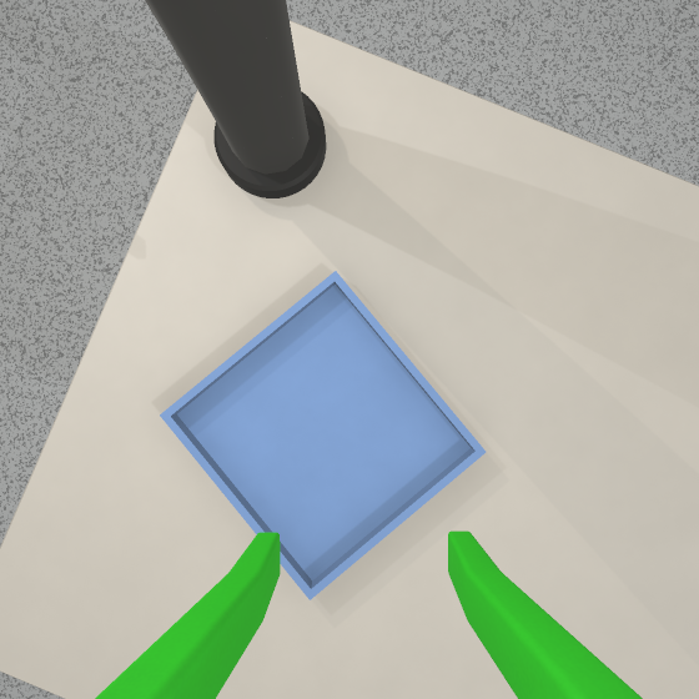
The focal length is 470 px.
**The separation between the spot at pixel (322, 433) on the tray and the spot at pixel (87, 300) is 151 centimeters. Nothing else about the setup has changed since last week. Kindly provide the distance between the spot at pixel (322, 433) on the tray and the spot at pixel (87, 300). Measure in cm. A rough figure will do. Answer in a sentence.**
You said it's 151 centimeters.

